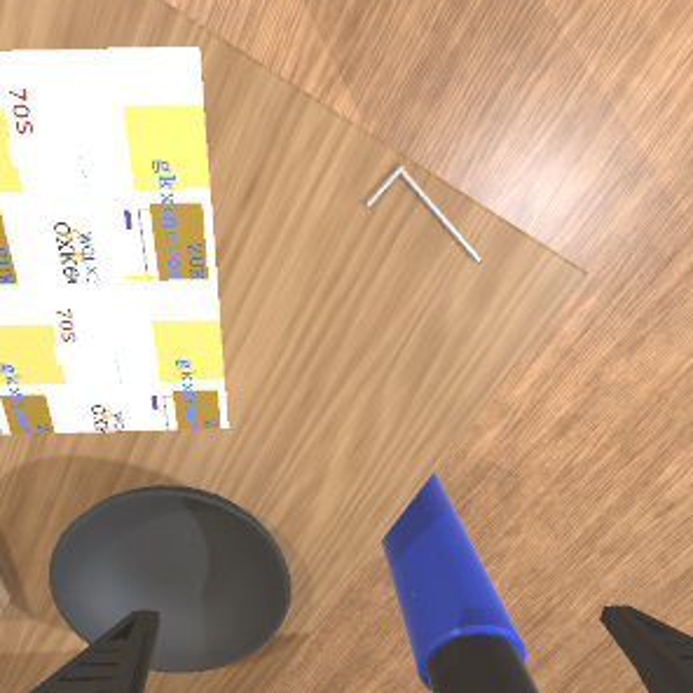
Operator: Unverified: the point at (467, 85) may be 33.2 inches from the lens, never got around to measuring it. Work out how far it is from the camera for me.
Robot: approx. 38.9 inches
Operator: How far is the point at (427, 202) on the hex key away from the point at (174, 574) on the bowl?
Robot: approx. 12.2 inches
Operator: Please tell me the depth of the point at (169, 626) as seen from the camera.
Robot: approx. 14.8 inches
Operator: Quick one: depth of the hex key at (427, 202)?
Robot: approx. 12.8 inches
